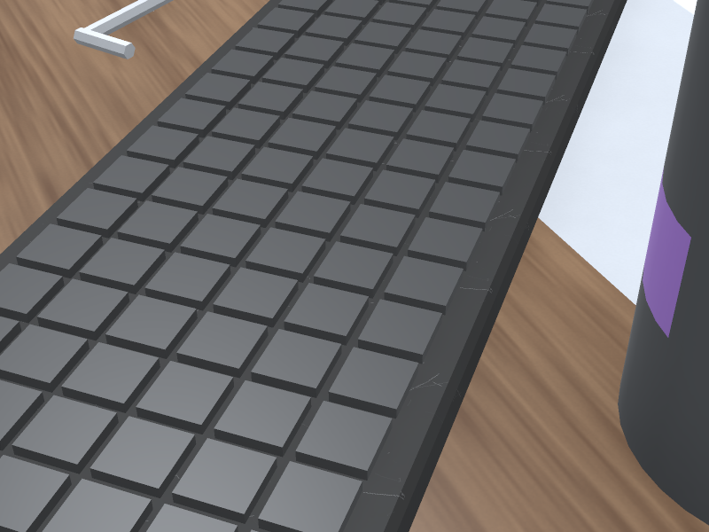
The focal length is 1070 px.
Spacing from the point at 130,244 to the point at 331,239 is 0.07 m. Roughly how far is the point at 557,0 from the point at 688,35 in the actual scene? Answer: ~0.077 m
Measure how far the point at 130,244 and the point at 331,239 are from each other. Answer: 0.07 m
